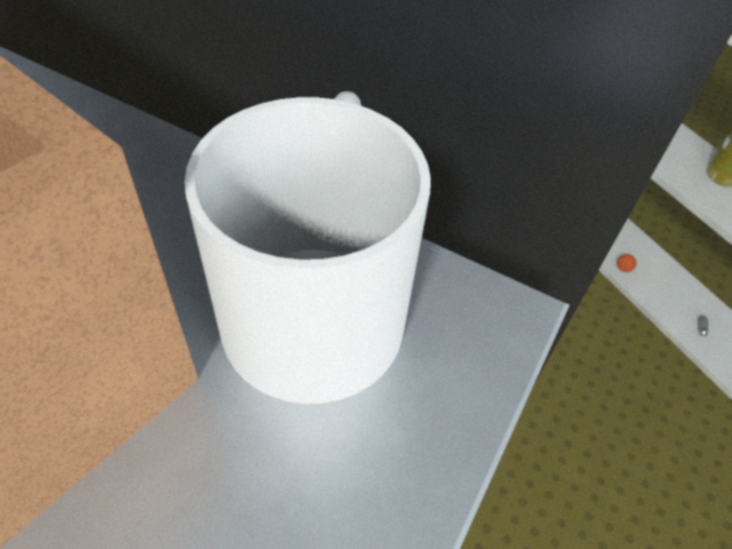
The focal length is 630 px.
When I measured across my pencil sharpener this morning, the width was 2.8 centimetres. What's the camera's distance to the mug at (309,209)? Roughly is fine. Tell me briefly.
The camera depth at the mug at (309,209) is 27 centimetres.
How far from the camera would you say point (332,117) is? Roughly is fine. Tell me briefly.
The distance between the lens and point (332,117) is 23 centimetres.
